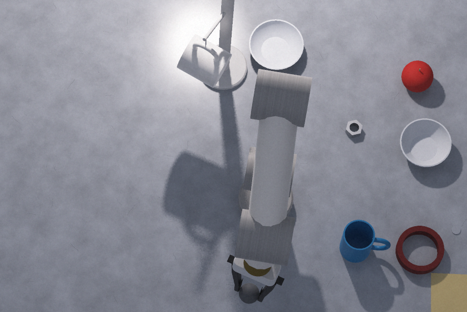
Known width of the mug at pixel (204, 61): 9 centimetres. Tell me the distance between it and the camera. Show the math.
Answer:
Physical size: about 9.0 cm, as given
Edge pixels: (185, 50), (223, 71)
Apparent size = sqrt((223 - 185)^2 + (71 - 50)^2) = 43 px
Focal length: about 1810 px
Depth = focal length * physical size / apparent size = 1810 * 9.0 / 43 = 378.8 cm
